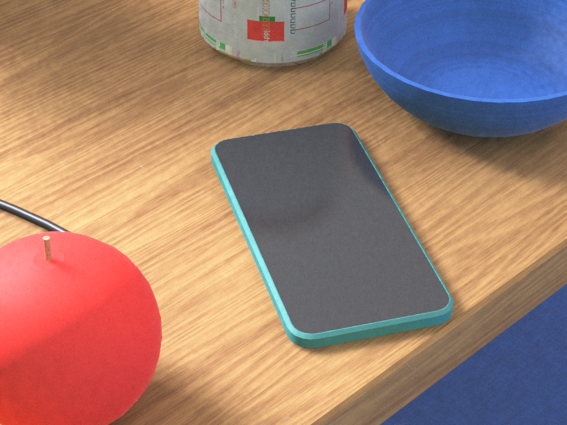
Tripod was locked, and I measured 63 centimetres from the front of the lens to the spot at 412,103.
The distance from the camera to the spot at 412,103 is 63 centimetres.
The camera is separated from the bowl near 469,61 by 70 centimetres.
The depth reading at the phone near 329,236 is 58.9 centimetres.
